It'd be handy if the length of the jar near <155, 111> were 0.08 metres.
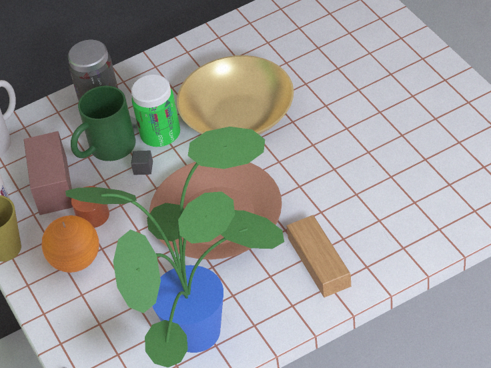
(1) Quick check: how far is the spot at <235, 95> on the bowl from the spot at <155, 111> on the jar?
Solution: 0.16 metres
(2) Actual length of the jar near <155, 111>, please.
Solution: 0.11 metres
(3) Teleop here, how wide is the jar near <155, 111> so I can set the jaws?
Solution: 0.06 metres
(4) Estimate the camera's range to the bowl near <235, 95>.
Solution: 1.88 metres
